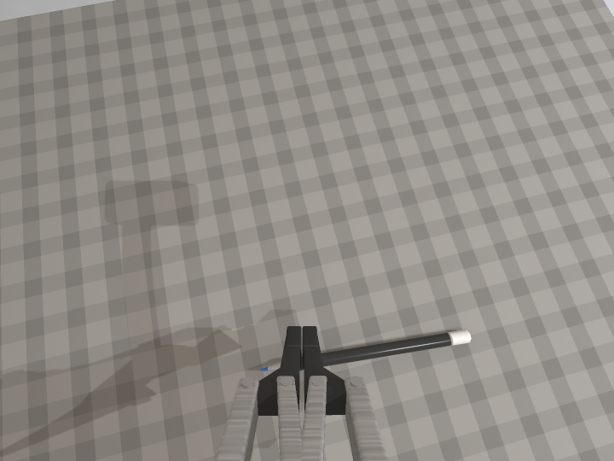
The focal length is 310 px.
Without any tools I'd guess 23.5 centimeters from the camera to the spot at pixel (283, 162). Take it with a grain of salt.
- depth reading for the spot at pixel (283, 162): 20.7 centimeters
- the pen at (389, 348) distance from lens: 17.2 centimeters
